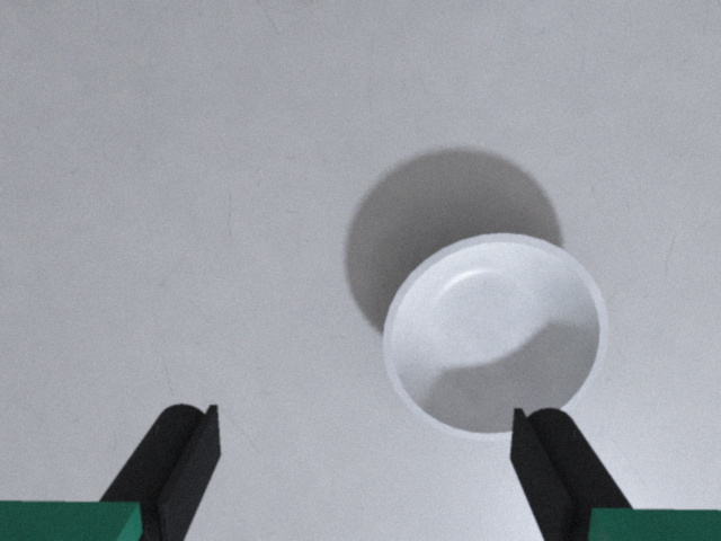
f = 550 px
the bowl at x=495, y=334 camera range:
8.1 in.
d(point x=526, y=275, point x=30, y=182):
7.1 in.
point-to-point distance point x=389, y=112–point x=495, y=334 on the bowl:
3.5 in.
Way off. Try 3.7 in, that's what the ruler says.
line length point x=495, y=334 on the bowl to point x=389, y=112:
3.7 in.
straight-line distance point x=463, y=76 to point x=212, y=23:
3.5 in.
